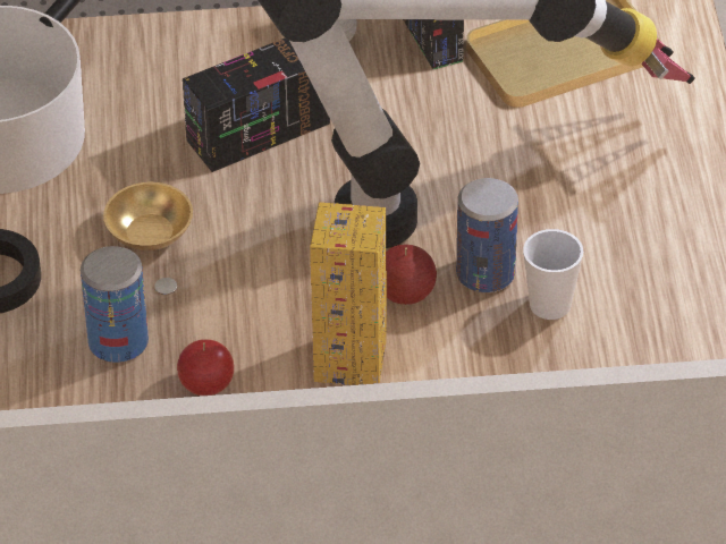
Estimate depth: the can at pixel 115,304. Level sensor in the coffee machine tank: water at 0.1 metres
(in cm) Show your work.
Real size ≈ 13.2 cm
Edge pixels: (109, 246), (119, 361)
Size in the image = √((119 − 109)² + (361 − 246)²) = 115 px
Focal length ≈ 3020 px
Distance = focal length × real size ÷ size in the image = 3020 × 13.2 ÷ 115 = 346.6 cm
